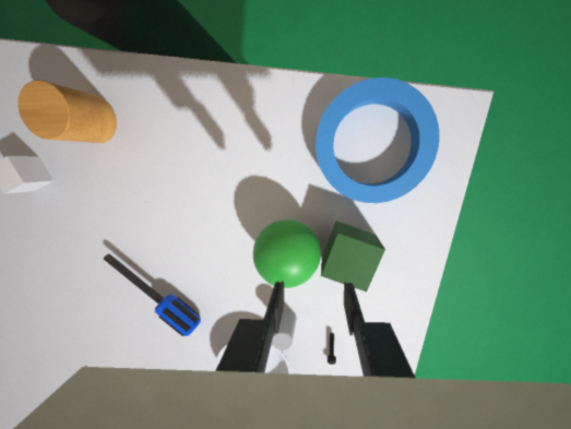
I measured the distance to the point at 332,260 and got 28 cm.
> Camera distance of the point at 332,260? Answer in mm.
280
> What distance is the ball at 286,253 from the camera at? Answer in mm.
263
